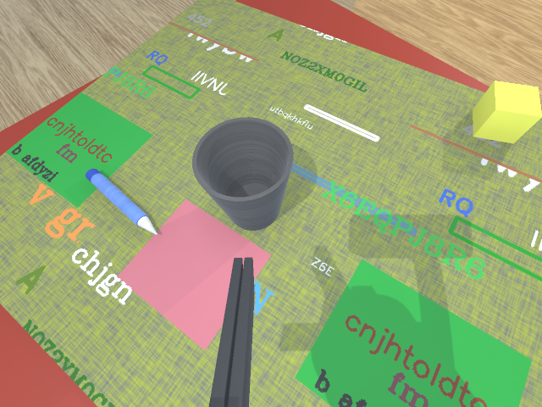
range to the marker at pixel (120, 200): 275 millimetres.
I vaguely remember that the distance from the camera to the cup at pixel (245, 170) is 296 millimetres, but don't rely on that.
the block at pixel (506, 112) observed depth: 268 millimetres.
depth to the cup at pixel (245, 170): 269 millimetres.
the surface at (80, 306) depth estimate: 246 millimetres.
